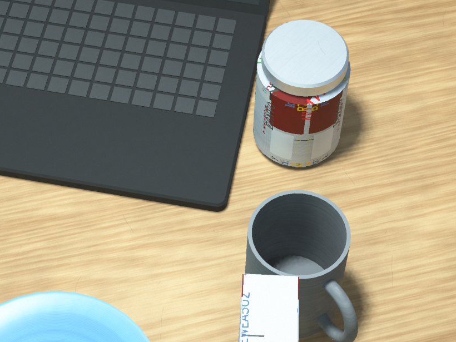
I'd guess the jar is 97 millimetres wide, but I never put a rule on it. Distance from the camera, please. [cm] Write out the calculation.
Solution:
Actual size ≈ 7.3 cm
Edges: (255, 89), (346, 97)
Size in the image = sqrt((346 - 255)^2 + (97 - 89)^2) = 91 px
Focal length ≈ 1250 px
Distance from the camera = focal length * actual size / size in the image = 1250 * 7.3 / 91 = 100.3 cm
